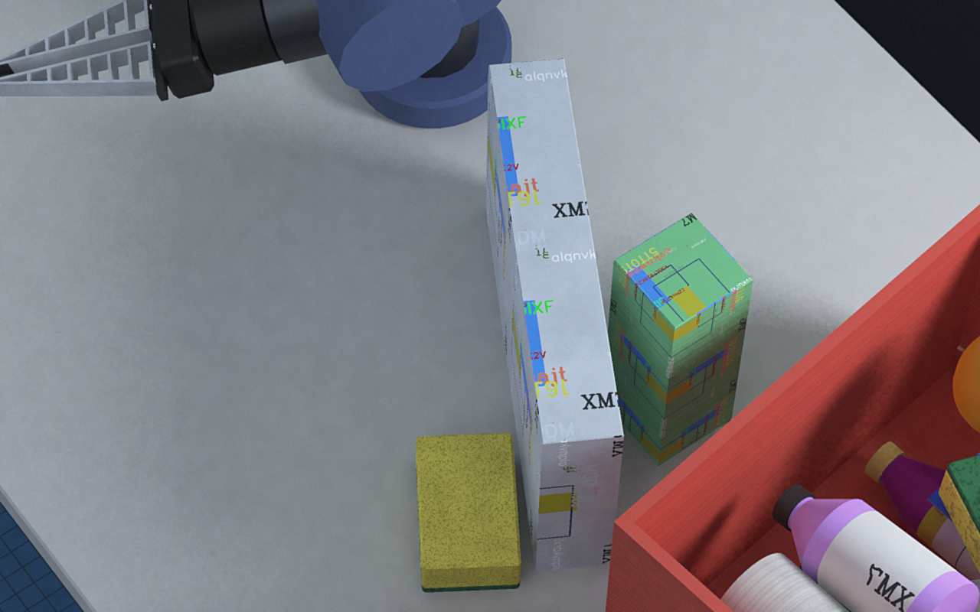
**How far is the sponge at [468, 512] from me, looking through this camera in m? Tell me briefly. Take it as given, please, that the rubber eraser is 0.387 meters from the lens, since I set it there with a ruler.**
I'd say 2.22 m.

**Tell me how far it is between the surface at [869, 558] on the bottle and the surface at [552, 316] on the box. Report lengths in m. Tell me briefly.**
Somewhere around 0.28 m.

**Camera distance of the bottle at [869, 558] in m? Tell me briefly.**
2.04 m.

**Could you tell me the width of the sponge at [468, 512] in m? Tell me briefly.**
0.07 m, roughly.

